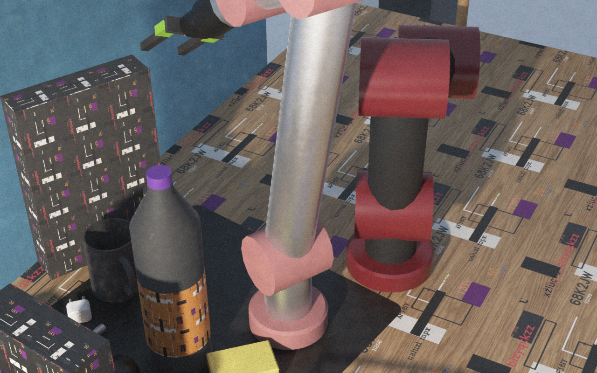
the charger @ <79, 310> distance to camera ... 1.34m.
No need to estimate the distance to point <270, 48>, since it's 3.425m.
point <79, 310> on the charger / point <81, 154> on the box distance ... 0.224m.
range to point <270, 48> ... 3.425m.
